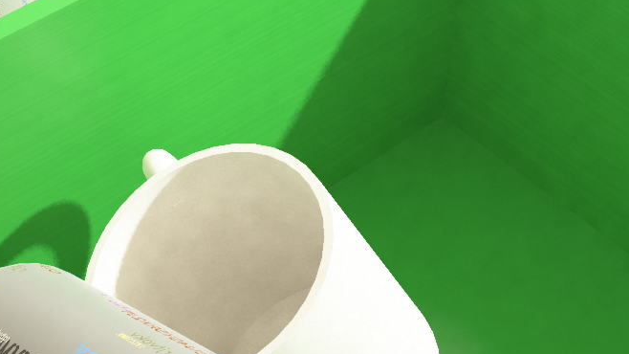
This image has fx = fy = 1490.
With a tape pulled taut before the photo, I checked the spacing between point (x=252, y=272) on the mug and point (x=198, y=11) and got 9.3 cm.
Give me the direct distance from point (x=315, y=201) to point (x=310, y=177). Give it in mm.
25
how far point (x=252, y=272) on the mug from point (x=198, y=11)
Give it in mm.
93
